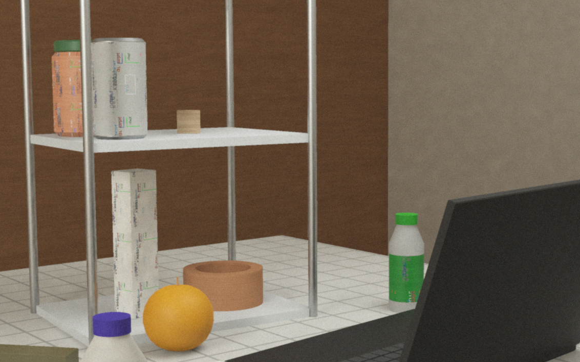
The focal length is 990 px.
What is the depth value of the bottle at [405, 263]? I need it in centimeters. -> 132.2 cm
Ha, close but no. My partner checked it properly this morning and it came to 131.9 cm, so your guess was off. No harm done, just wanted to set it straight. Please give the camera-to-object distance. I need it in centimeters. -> 131.9 cm
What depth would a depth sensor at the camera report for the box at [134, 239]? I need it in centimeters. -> 125 cm
